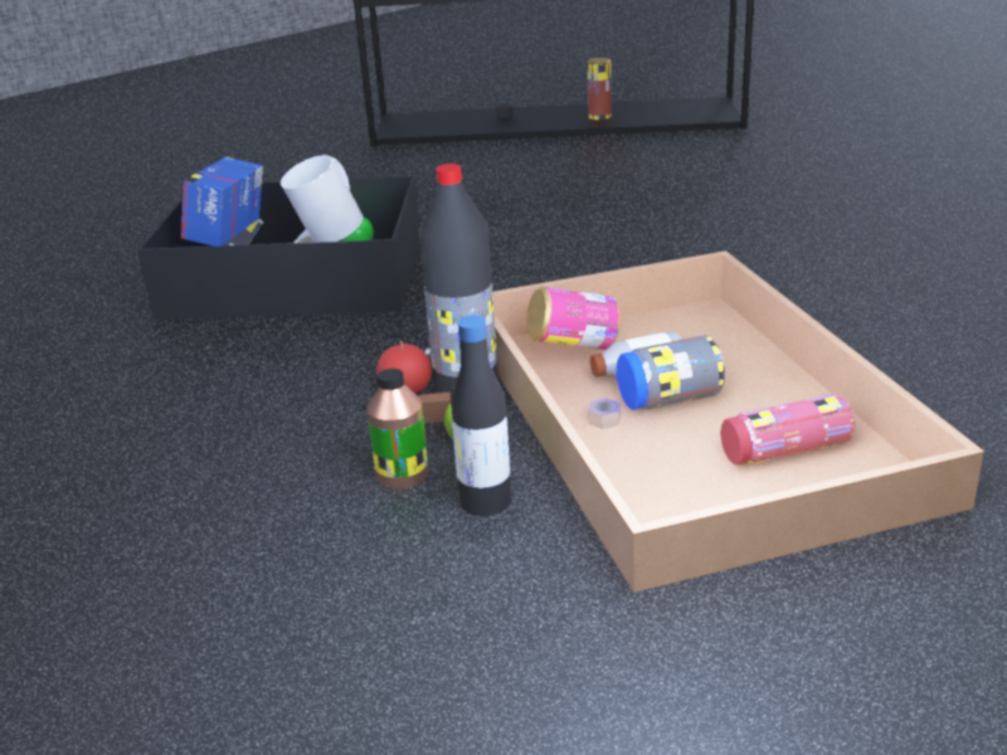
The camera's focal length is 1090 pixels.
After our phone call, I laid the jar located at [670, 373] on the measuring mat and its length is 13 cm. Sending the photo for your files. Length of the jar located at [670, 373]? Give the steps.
Real span ≈ 13.0 cm (your figure)
Answer: 13.0 cm
